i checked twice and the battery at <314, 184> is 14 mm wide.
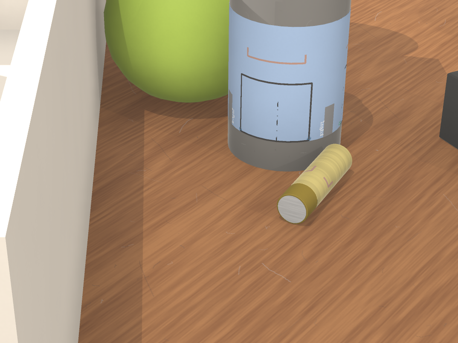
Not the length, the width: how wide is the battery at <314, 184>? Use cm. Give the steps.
True span = 1.4 cm (as stated)
There's nothing to calculate: the width is 1.4 cm.
